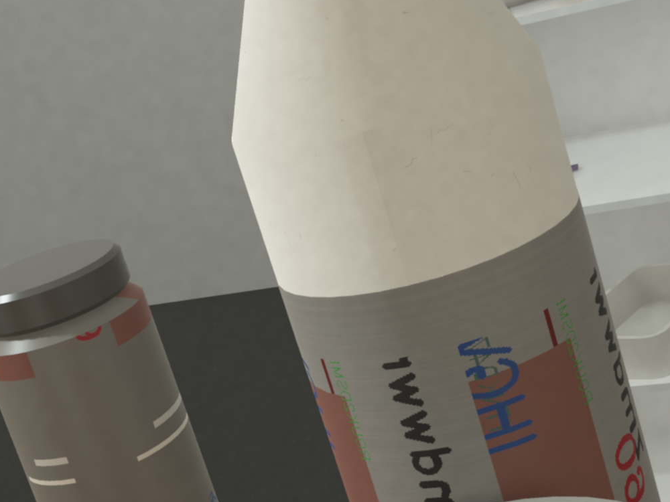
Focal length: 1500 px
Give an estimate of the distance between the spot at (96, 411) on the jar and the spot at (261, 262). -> Approx. 2.647 m.
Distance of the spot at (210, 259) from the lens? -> Approx. 3.217 m.
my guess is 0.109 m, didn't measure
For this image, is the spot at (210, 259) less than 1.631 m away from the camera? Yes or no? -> No.
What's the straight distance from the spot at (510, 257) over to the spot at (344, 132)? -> Approx. 0.047 m.
